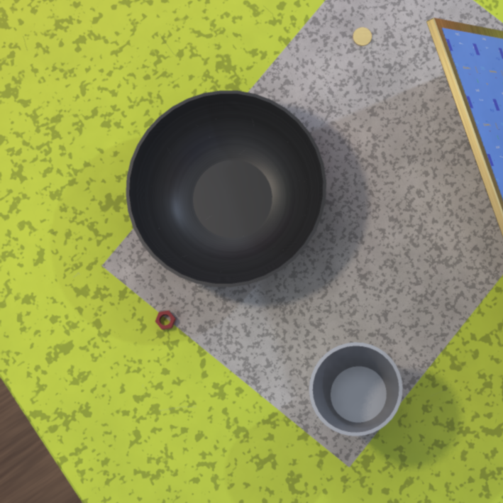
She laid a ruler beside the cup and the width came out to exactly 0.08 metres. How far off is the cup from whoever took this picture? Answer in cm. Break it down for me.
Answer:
Physical size ≈ 8.0 cm (given)
Endpoints: (309, 389), (401, 389)
Size in pixels = 401 − 309 = 92 px
Focal length ≈ 1740 px
Distance = focal length × physical size / size in pixels = 1740 × 8.0 / 92 = 151.3 cm
